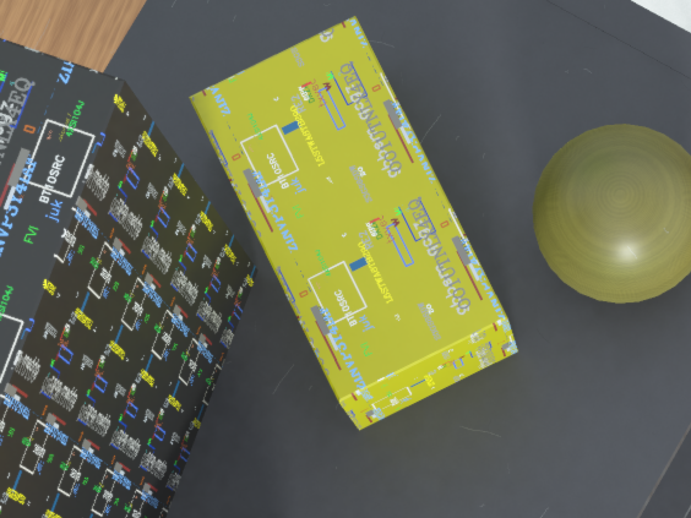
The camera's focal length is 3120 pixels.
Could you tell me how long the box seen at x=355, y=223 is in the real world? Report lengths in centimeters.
13.9 centimeters.
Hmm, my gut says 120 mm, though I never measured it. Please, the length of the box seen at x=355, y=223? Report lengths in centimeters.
13.9 centimeters.
